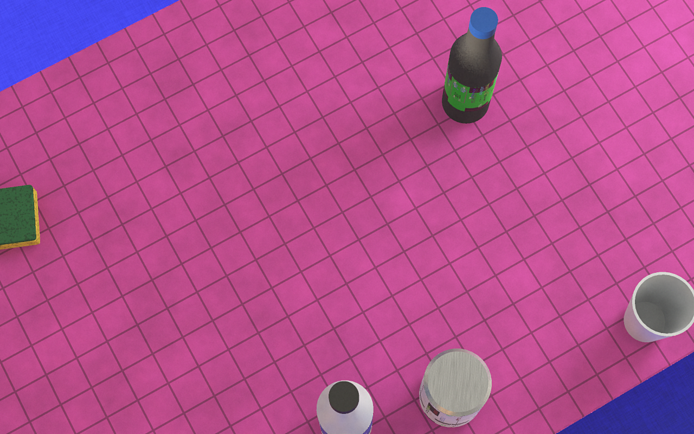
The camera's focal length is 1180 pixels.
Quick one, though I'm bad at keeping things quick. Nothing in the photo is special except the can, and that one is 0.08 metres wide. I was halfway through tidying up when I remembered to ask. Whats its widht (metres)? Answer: 0.08 metres.
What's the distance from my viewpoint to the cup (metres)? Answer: 1.56 metres.
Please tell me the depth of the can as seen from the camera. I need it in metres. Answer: 1.42 metres.
